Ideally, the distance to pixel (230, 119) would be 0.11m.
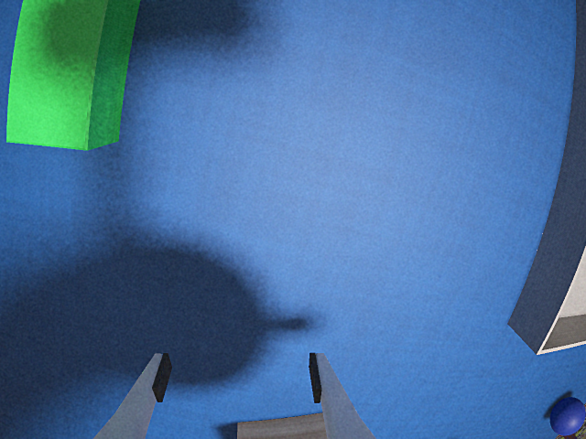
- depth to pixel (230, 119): 0.12m
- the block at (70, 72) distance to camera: 0.08m
